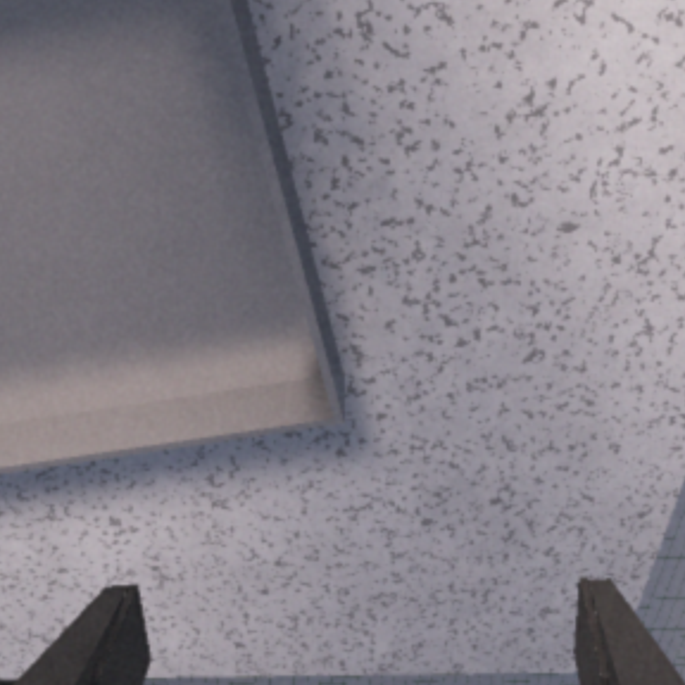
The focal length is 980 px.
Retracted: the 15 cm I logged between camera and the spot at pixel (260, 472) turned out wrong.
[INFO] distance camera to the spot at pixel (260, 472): 67 cm
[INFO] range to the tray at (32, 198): 53 cm
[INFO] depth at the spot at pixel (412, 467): 66 cm
